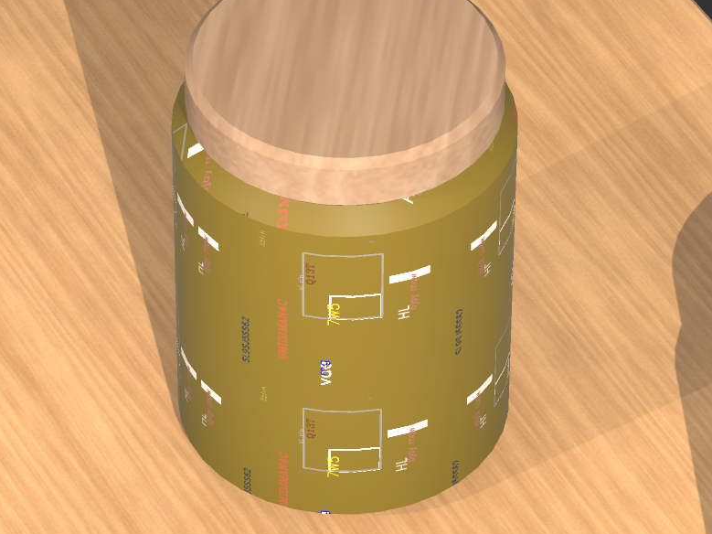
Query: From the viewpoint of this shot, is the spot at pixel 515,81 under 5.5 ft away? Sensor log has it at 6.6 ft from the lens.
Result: No.
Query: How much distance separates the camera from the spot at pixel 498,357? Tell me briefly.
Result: It's 6 ft away.
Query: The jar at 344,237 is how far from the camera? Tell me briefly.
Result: Depth: 5.7 ft.
